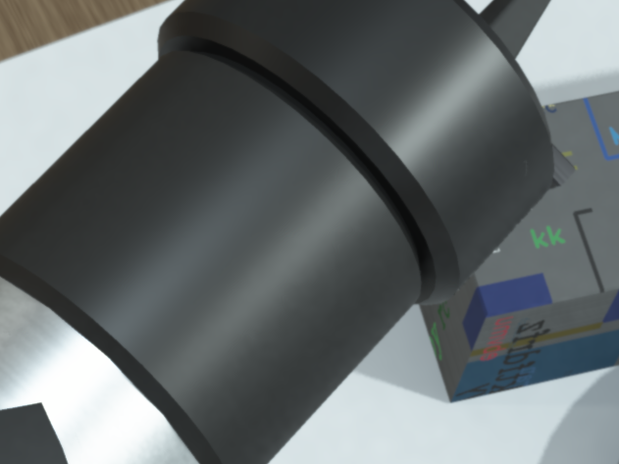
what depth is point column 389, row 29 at 46.5 centimeters.
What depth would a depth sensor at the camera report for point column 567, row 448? 79.4 centimeters.
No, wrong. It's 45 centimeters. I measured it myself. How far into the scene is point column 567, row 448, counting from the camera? 45 centimeters.
